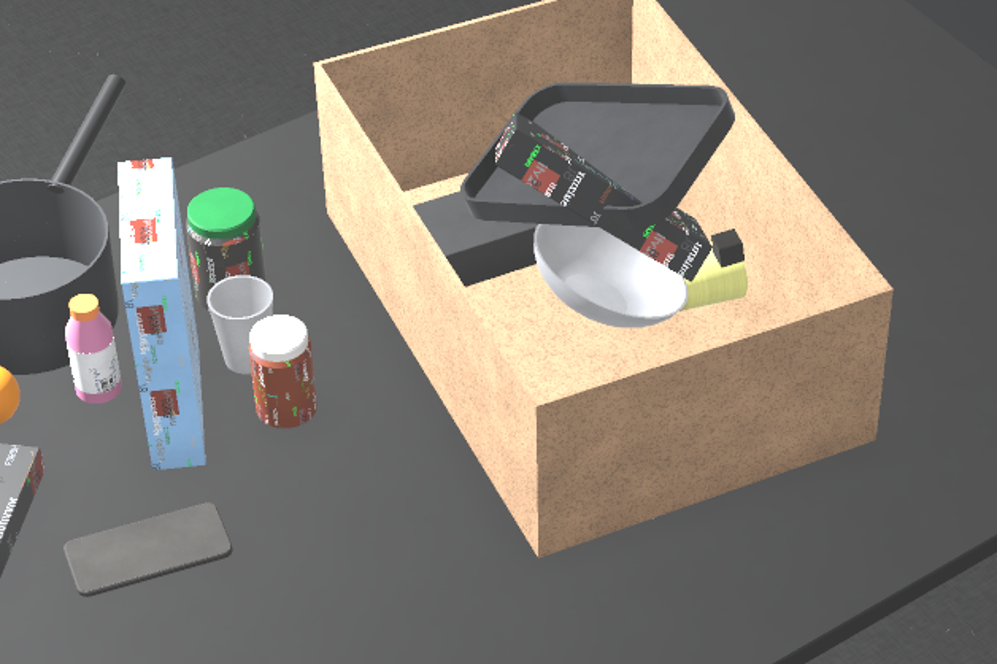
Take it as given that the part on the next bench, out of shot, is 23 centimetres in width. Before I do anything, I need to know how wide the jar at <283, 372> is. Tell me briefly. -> Width-wise, the jar at <283, 372> comes in at 6 centimetres.
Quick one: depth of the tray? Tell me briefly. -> The camera is separated from the tray by 278 centimetres.
